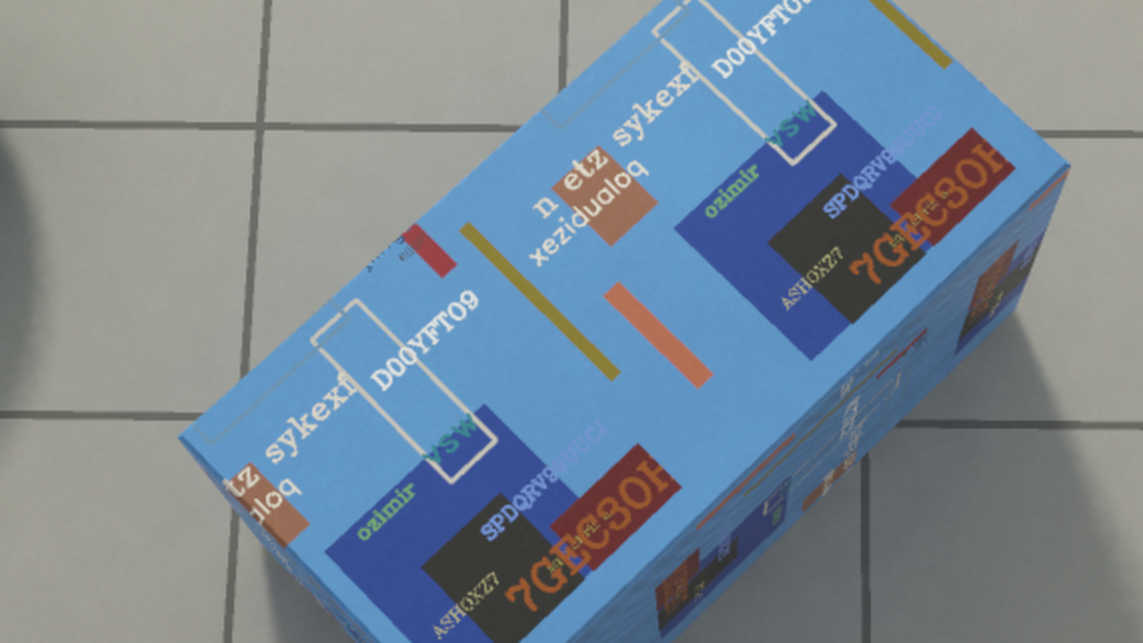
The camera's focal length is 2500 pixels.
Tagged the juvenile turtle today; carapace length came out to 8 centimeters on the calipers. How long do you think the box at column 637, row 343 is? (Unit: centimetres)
Approx. 13.1 centimeters.
